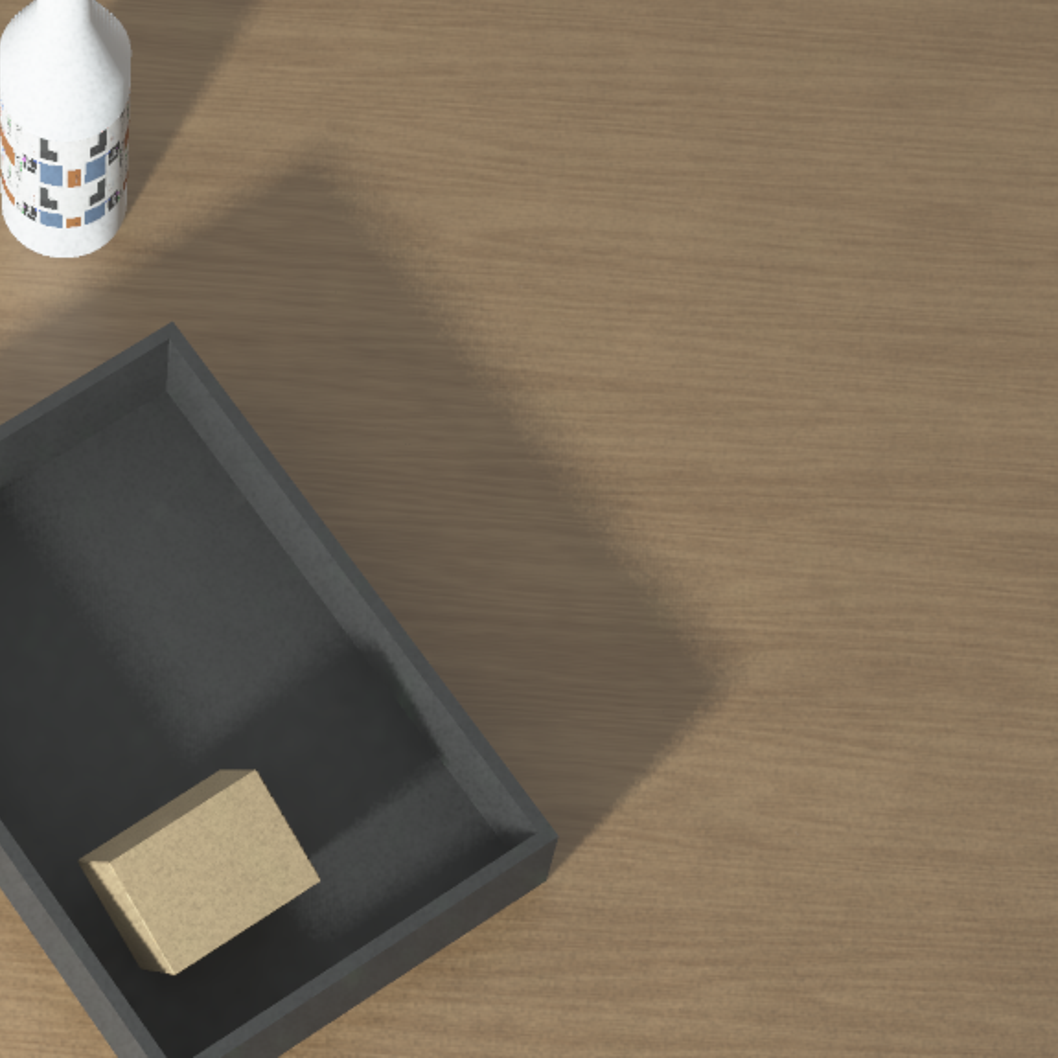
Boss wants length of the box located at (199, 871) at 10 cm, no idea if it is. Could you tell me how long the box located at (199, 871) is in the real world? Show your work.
Depth ≈ 266.5 cm
Opposite edges: (115, 924), (284, 817)
Size in the image = √((284 - 115)² + (924 - 817)²) = 200 px
Focal length ≈ 4830 px
Real size = depth · size in the image / focal length = 266.5 · 200 / 4830 = 11.0 cm
